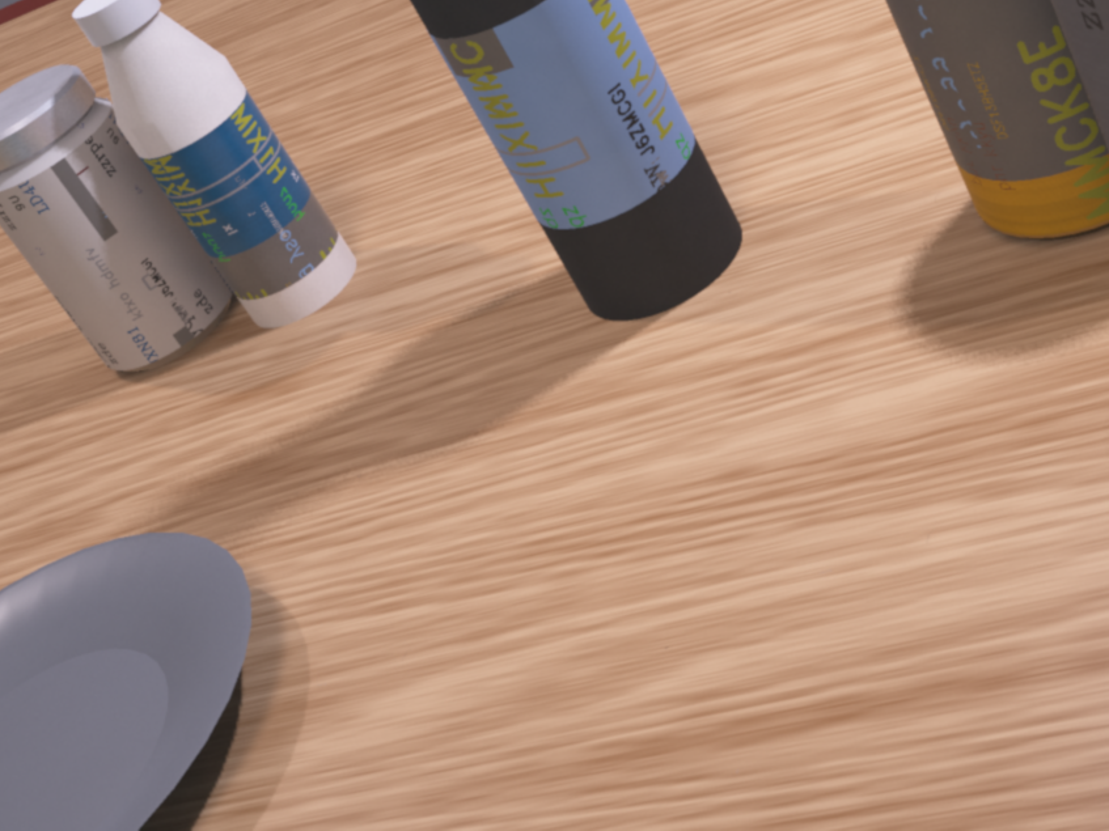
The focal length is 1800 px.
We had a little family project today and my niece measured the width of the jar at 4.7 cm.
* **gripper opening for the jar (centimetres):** 4.7
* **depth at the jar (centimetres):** 55.4
